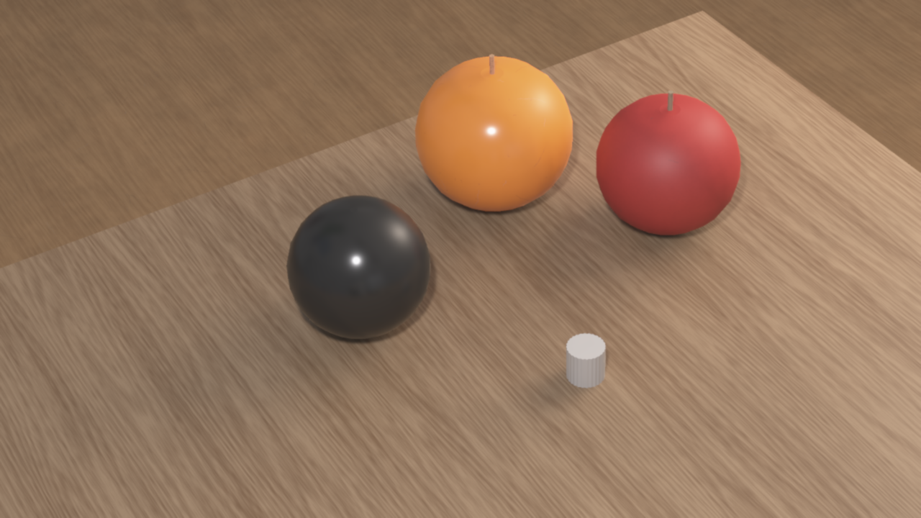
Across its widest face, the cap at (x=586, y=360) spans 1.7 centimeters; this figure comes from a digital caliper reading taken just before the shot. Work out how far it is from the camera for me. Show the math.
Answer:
Physical size = 1.7 cm (your figure)
Endpoints: (566, 360), (604, 360)
Apparent size = 604 - 566 = 38 px
Focal length ≈ 1960 px
Depth = focal length · physical size / apparent size = 1960 · 1.7 / 38 = 87.7 cm
